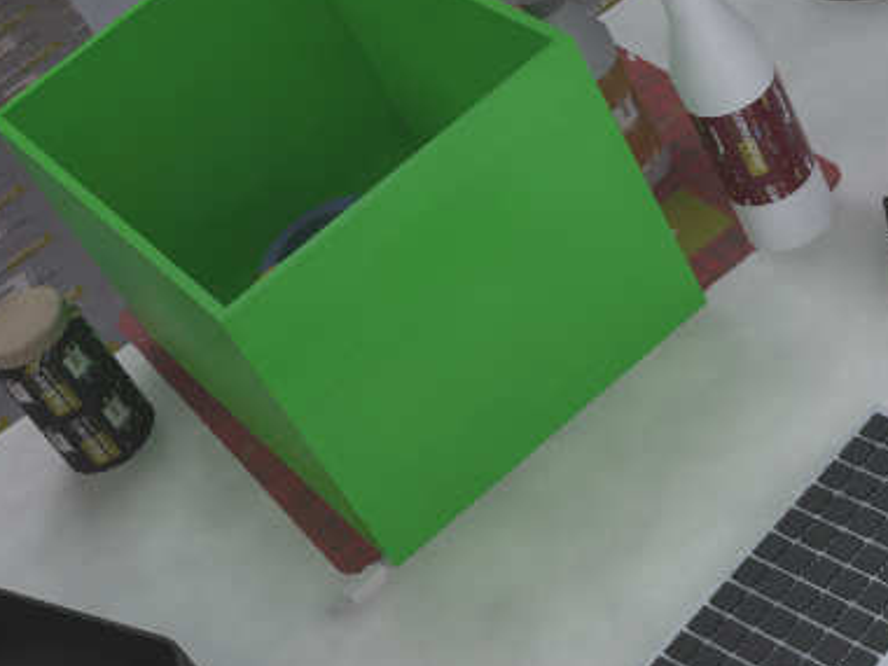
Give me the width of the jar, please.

Probably around 0.07 m.

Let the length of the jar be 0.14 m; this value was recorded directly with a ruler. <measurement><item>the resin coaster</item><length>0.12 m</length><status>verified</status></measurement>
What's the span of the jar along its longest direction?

0.14 m end to end.

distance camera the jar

1.51 m from the camera.

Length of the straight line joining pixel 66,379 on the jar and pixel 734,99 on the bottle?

0.51 m

